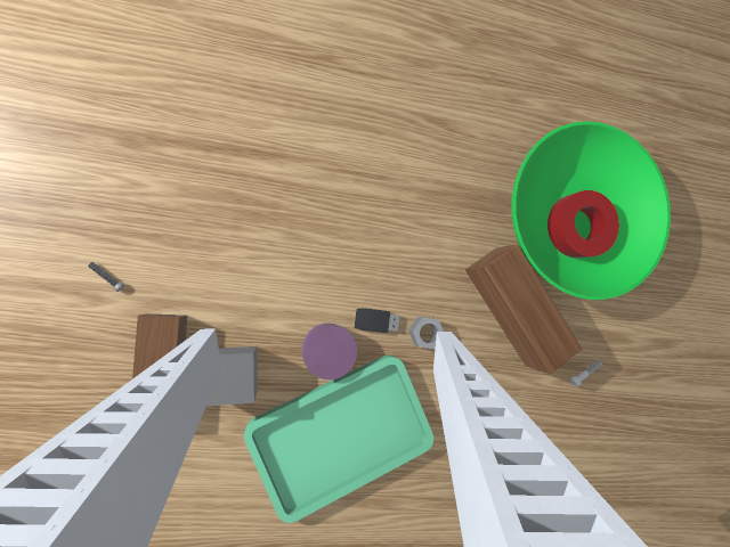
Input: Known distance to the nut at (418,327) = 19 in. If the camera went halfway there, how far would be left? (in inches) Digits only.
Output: 9.5
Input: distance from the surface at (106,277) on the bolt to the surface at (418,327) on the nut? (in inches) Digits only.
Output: 13.4
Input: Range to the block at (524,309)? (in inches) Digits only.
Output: 18.5
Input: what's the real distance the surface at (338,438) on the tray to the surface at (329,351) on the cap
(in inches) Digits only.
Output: 4.1
